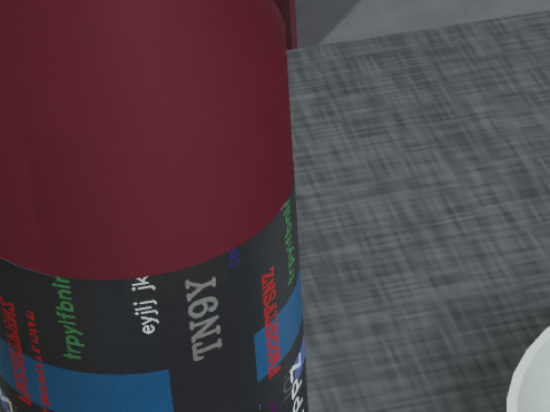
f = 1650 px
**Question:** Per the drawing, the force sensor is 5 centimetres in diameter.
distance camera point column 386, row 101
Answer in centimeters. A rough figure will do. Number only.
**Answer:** 69

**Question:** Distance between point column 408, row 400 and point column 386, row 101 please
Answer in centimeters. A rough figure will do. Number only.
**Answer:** 19

